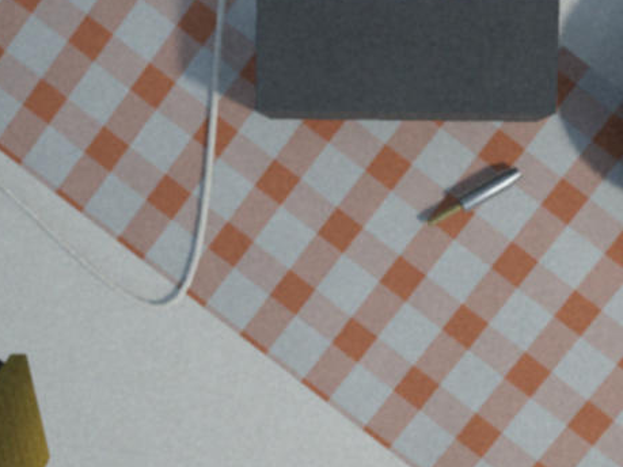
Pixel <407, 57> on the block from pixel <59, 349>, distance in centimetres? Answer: 22.1 cm
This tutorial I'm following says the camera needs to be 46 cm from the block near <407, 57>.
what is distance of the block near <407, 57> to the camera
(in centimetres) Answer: 32.6 cm
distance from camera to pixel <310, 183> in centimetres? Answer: 37.6 cm
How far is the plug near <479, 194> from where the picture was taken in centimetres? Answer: 36 cm
